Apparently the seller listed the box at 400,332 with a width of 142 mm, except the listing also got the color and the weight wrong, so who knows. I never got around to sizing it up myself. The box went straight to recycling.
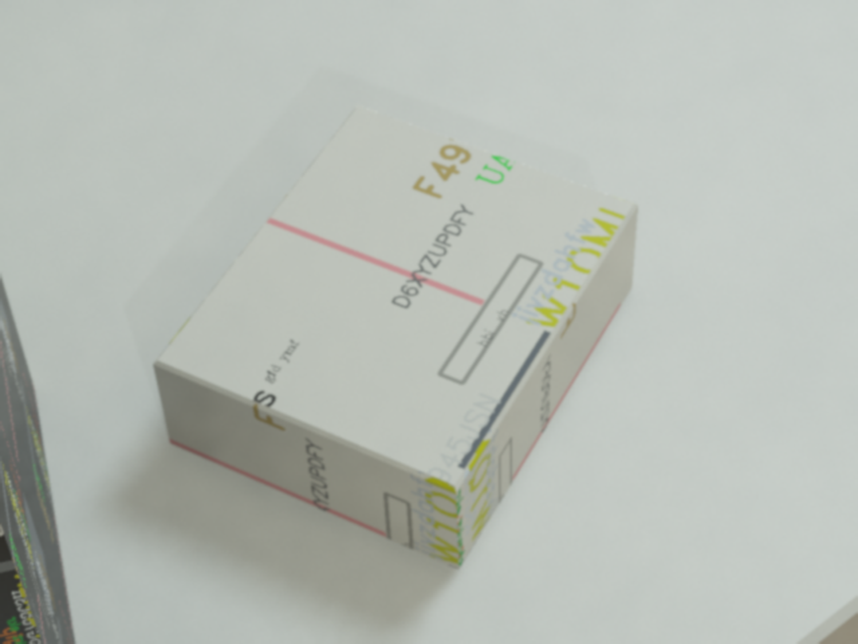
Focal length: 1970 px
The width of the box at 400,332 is 72 mm.
